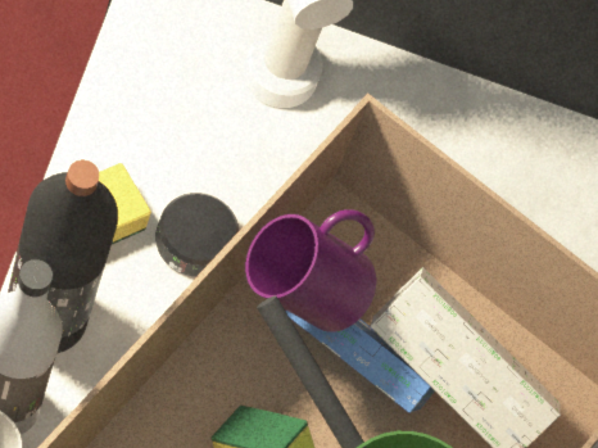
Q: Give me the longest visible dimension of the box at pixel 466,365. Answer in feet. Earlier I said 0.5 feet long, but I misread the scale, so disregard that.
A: Somewhere around 0.7 feet.
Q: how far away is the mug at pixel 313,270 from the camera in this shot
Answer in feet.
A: Estimated at 8.7 feet.
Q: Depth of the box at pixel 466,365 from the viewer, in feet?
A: I'd say 9 feet.
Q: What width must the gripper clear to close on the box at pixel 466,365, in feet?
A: 0.3 feet, roughly.
